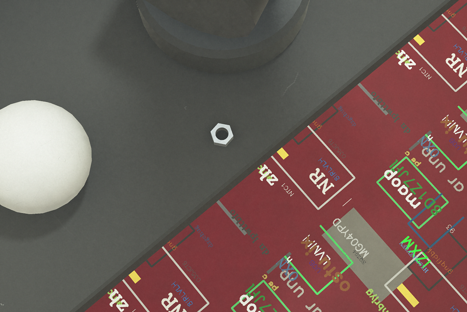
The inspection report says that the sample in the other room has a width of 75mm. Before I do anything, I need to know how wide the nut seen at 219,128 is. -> 13mm or so.
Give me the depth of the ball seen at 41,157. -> 377mm from the camera.
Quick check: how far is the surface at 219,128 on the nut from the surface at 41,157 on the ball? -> The distance is about 117mm.
